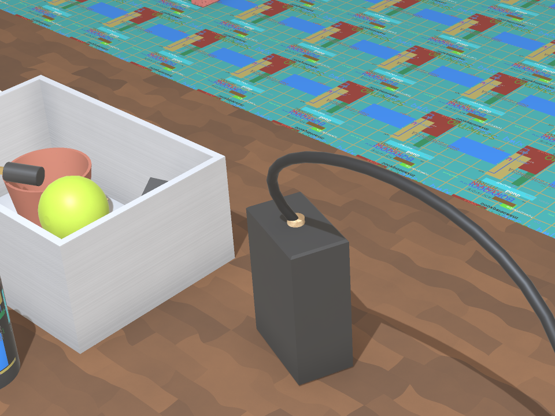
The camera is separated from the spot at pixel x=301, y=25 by 3.256 metres.
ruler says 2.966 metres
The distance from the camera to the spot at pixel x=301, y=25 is 2.966 metres.
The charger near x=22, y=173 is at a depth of 1.069 metres.
